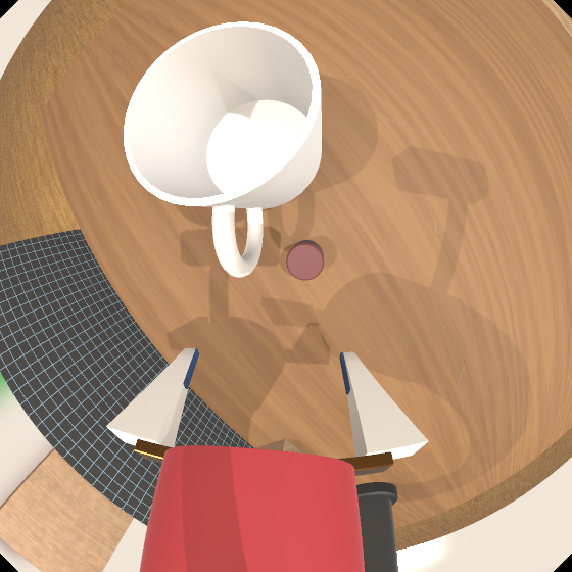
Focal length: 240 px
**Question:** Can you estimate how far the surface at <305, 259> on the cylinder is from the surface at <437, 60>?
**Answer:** 20.5 centimeters

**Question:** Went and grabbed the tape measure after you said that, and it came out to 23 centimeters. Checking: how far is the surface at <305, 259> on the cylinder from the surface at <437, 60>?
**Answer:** 23 centimeters

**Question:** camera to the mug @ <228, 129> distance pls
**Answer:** 16.7 centimeters

